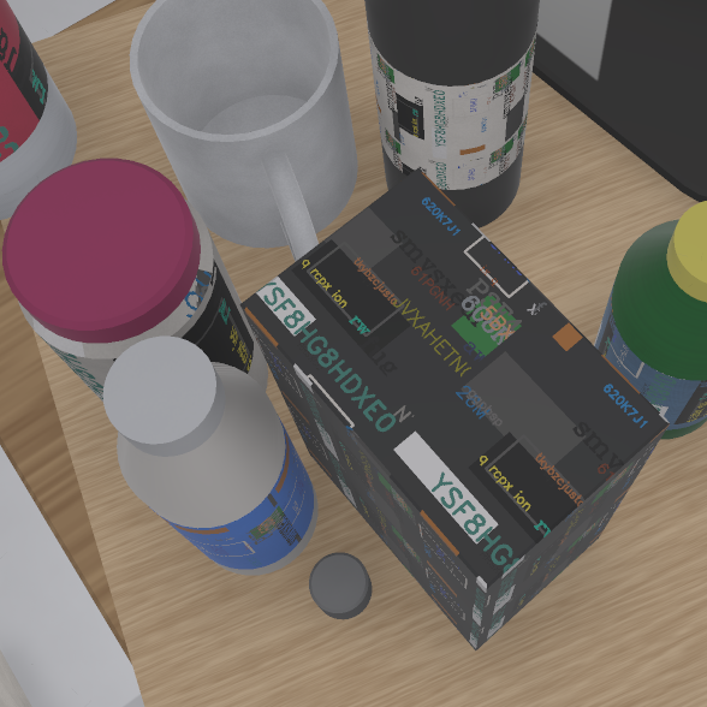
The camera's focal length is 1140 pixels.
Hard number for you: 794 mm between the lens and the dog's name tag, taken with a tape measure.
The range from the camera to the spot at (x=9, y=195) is 493 mm.
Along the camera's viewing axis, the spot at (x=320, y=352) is 302 mm out.
